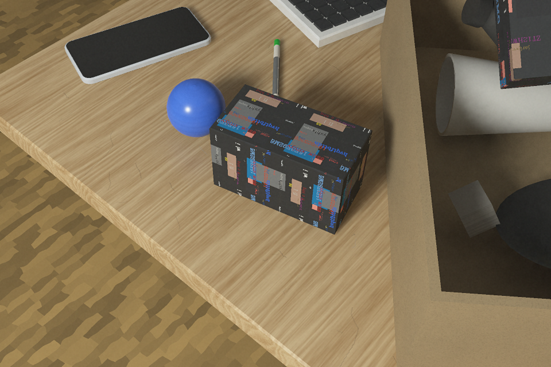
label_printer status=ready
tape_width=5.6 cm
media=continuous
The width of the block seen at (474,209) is 2.7 cm.
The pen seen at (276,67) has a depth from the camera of 69.3 cm.
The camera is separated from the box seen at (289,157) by 51.9 cm.
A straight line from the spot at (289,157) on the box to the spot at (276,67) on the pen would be 20.3 cm long.
